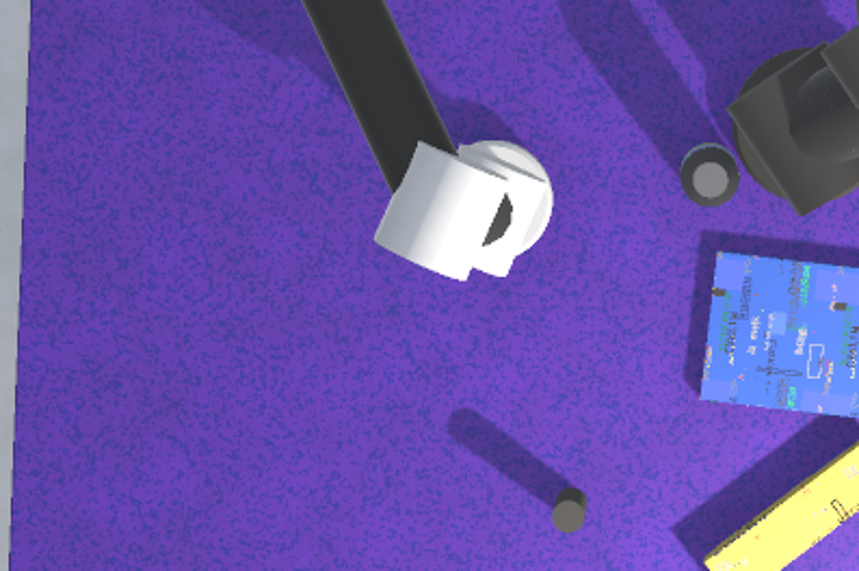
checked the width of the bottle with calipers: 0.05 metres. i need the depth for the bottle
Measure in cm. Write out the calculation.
Physical size = 5.0 cm (given)
Edges: (682, 175), (738, 175)
Size in the image = 738 − 682 = 56 px
Focal length ≈ 3820 px
Depth = focal length × physical size / size in the image = 3820 × 5.0 / 56 = 341.1 cm
